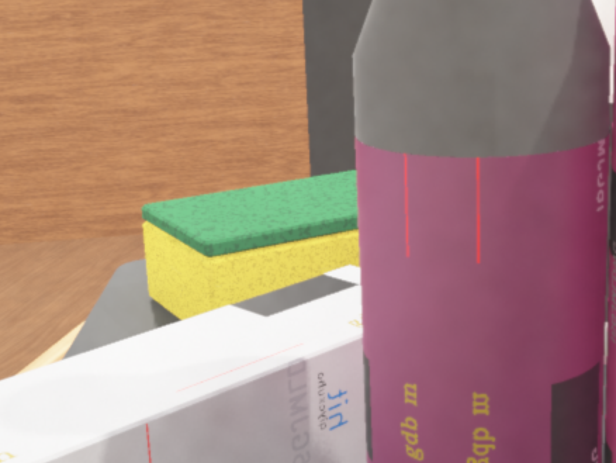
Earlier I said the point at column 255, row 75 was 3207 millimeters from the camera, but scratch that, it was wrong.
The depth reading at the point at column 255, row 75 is 3671 millimeters.
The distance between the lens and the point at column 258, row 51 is 3651 millimeters.
